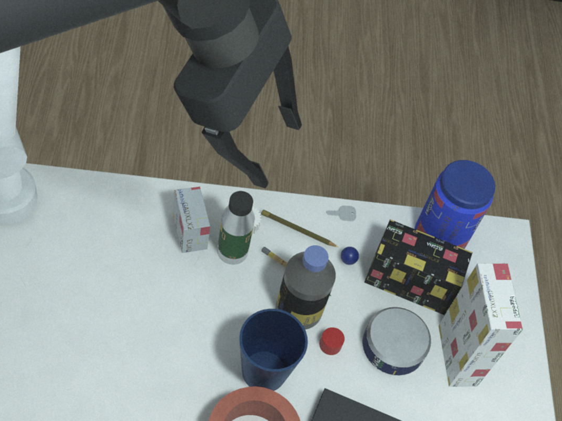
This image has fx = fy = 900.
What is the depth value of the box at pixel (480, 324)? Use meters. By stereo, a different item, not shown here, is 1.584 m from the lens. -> 1.059 m
